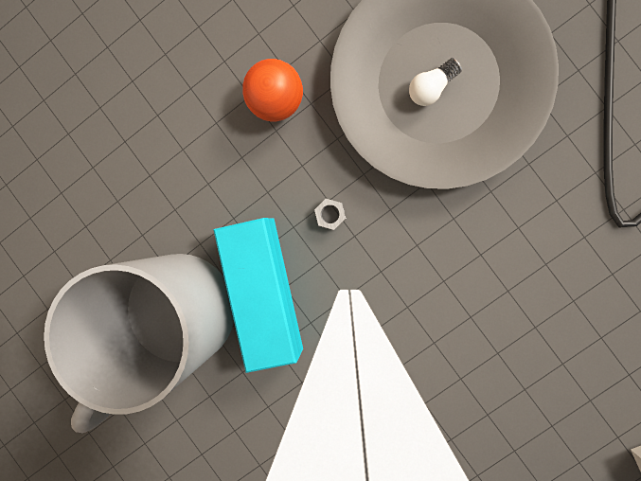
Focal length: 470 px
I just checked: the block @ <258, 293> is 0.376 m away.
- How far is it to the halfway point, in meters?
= 0.188
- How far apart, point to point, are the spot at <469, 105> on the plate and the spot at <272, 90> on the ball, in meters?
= 0.167
